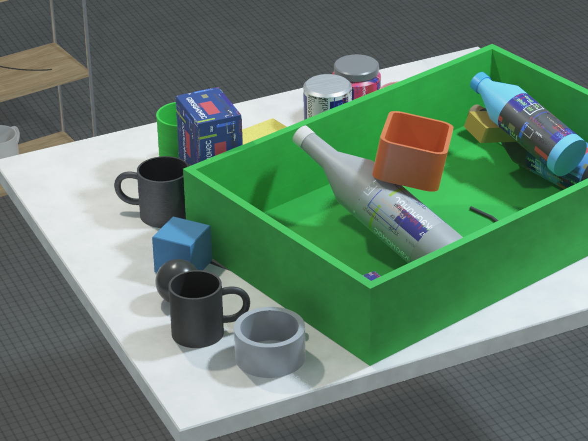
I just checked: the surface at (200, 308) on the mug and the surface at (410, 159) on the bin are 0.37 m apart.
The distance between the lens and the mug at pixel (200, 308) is 2.49 m.
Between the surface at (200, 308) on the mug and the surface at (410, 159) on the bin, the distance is 0.37 m.
